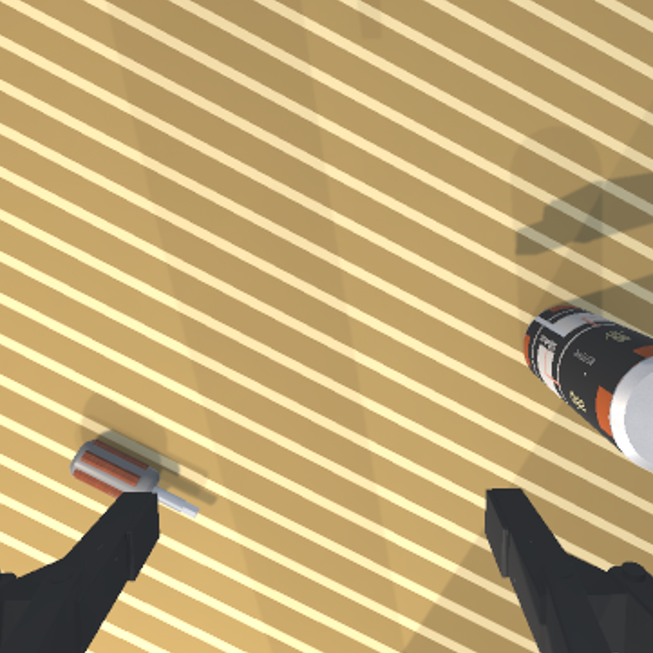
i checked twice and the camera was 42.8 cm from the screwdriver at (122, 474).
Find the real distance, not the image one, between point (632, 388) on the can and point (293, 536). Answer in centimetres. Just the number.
28.6

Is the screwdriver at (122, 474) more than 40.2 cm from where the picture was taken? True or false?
True.

